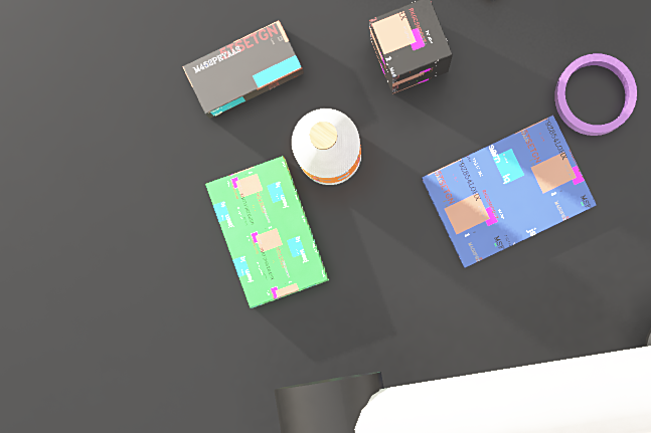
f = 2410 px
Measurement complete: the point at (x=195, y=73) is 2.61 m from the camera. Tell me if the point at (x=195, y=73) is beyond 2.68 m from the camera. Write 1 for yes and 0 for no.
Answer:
0
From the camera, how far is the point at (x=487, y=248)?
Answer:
2.64 m
